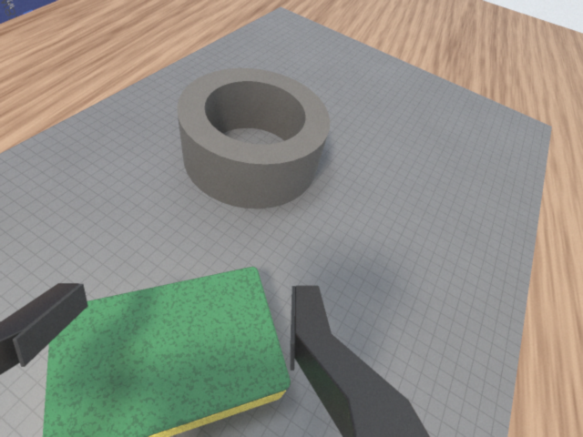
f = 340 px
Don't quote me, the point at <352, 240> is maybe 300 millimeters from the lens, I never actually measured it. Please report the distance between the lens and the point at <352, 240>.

about 258 millimeters

